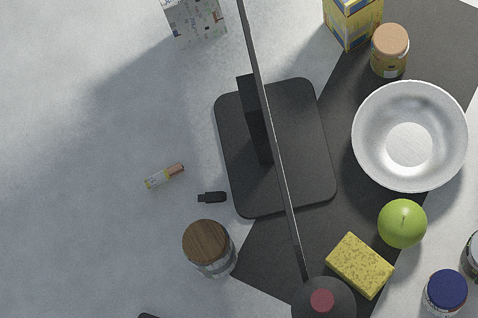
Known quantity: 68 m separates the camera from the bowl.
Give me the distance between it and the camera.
It looks closer to 1.68 m, so I'd double-check that 68 m.

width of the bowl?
Around 0.19 m across.

